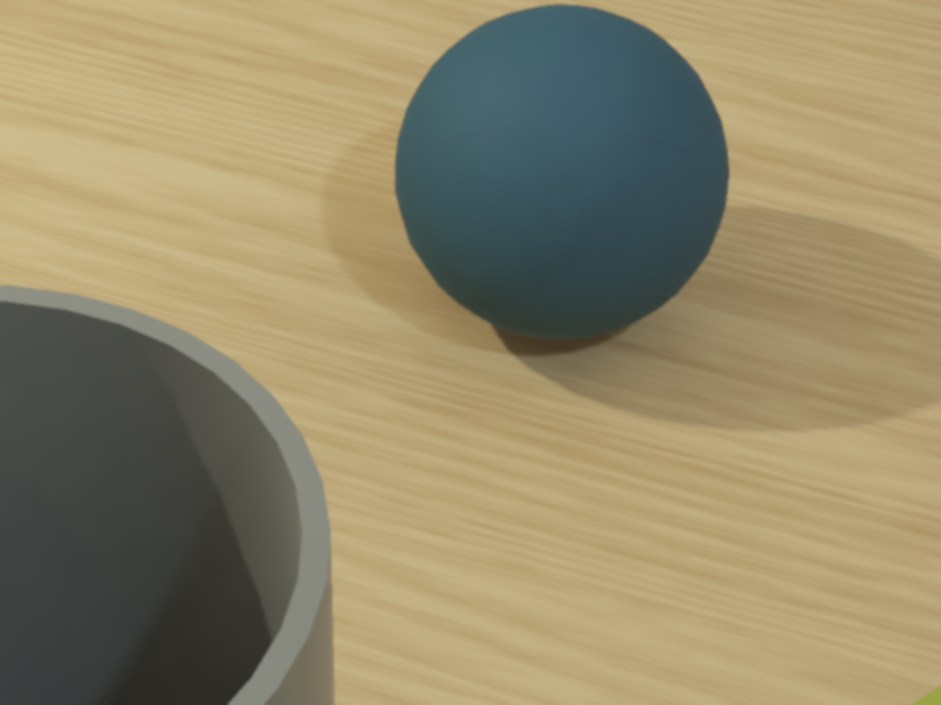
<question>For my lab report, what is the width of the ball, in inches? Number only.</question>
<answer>2.2</answer>
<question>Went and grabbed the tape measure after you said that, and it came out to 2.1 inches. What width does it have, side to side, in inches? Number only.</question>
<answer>2.1</answer>
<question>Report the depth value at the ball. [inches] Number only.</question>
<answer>15.5</answer>
